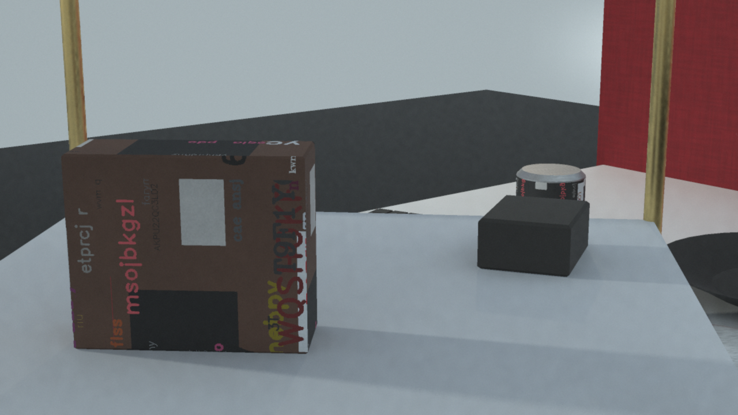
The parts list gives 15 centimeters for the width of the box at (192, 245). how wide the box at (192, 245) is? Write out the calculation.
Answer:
True size: about 15.0 cm (as stated)
No estimate is needed, so the answer is 15.0 cm.
